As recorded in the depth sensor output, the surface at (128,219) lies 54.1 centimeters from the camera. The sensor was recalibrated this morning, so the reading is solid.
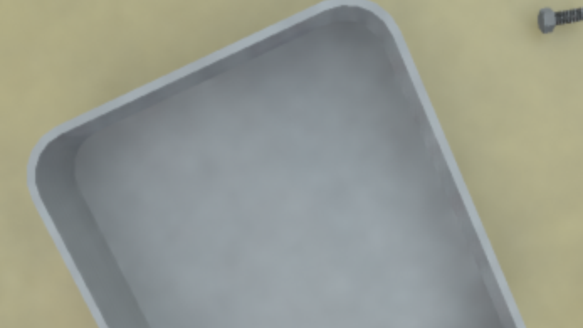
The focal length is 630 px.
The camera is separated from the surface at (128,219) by 54.1 centimeters.
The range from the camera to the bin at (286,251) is 53.6 centimeters.
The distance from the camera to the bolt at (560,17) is 50.1 centimeters.
